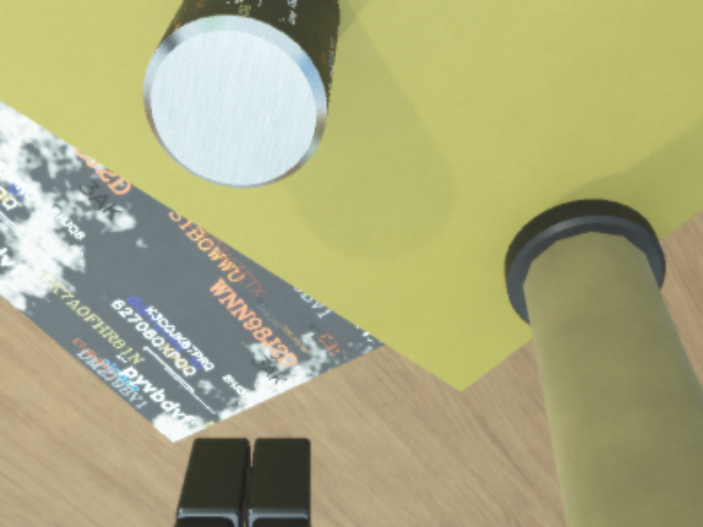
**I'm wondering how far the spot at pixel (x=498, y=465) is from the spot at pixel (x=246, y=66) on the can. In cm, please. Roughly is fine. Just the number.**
144

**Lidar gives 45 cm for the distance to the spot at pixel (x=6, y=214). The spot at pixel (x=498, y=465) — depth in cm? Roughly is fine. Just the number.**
149

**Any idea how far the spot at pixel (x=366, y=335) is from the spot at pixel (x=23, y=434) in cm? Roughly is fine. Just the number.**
121

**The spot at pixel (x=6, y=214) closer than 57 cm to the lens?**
Yes

